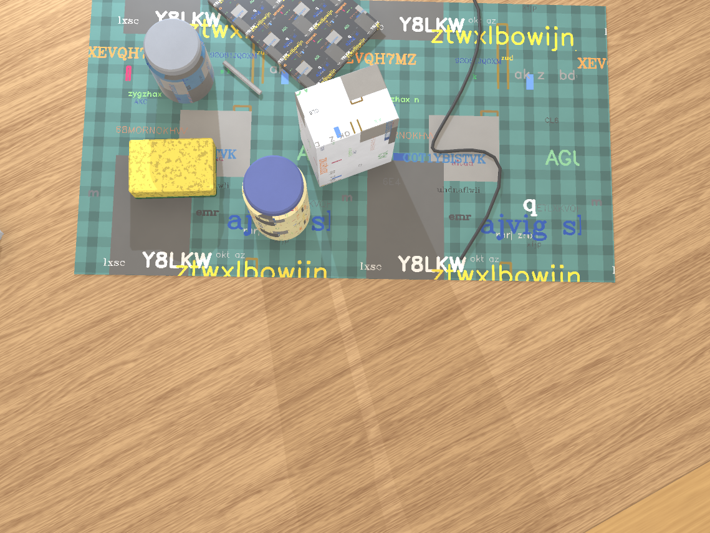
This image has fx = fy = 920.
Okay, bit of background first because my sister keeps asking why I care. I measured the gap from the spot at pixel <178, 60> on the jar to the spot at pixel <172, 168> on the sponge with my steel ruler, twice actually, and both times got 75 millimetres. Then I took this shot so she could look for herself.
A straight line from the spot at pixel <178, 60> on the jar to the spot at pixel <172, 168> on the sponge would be 75 millimetres long.
